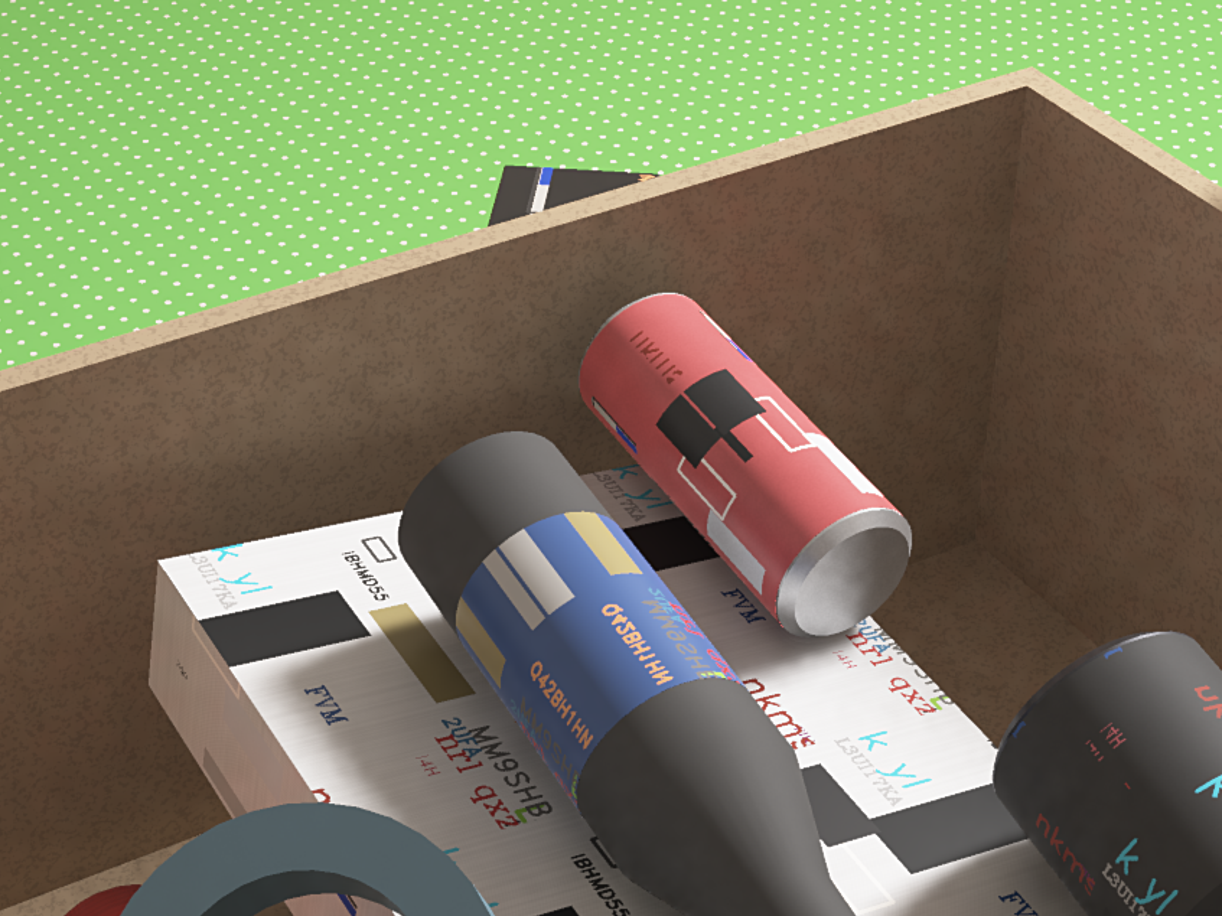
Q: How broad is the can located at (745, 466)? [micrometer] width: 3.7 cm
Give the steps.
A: Physical size = 3.7 cm (from the question)
So the width is 3.7 cm.
